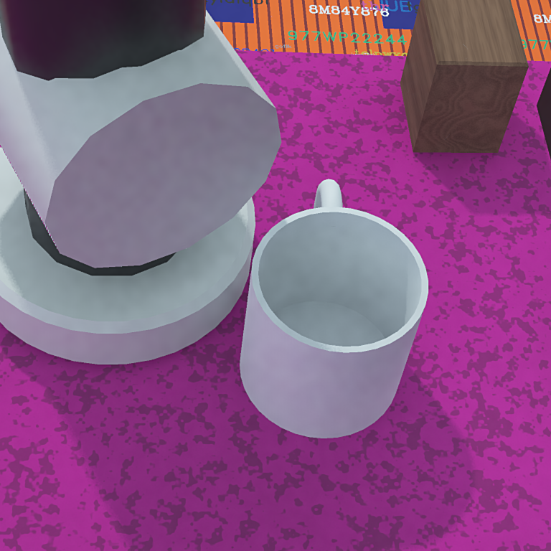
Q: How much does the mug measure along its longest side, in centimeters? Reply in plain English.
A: The span of the mug along its longest direction is 10.8 cm.
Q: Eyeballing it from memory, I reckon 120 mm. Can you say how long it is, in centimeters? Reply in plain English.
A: Along its longest axis, the mug measures 10.8 cm.
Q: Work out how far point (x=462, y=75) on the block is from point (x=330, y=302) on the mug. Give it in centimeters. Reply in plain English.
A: As the crow flies, point (x=462, y=75) on the block to point (x=330, y=302) on the mug is 14 cm.
